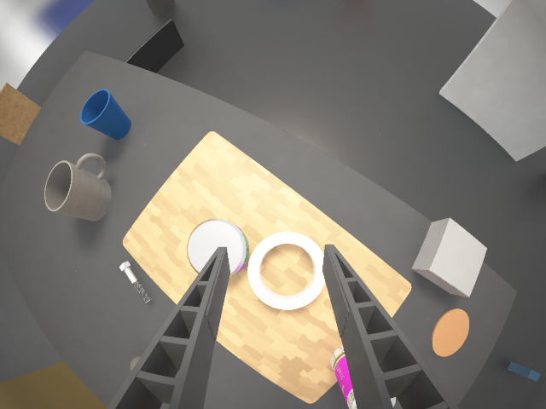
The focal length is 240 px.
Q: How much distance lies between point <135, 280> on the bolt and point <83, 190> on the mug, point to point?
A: ~6.6 inches
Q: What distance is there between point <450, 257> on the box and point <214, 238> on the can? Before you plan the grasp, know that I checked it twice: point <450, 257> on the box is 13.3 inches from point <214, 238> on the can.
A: 13.3 inches
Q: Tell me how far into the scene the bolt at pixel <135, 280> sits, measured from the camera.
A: ~12.7 inches
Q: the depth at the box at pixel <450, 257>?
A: ~10.5 inches
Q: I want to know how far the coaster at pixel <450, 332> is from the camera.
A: ~11.2 inches
